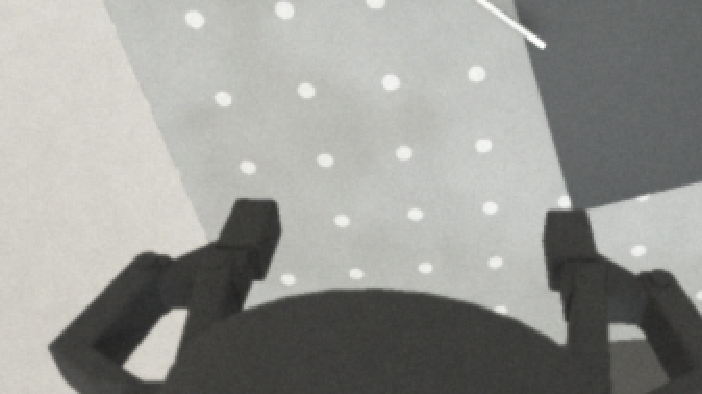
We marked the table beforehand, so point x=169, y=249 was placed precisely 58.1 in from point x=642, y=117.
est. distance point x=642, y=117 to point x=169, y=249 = 58.1 in
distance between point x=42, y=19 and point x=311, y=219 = 44.3 in
